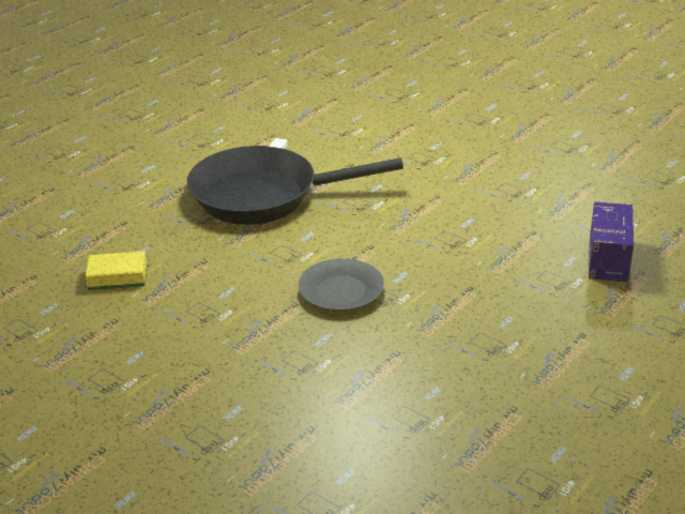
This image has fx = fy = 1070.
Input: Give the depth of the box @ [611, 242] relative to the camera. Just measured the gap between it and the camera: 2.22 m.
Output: The distance from the camera to the box @ [611, 242] is 2.22 m.
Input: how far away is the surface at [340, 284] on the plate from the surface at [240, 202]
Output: The 3D distance between the surface at [340, 284] on the plate and the surface at [240, 202] comes to 0.42 m.
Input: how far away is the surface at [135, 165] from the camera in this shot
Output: The surface at [135, 165] sits 2.73 m from the camera.
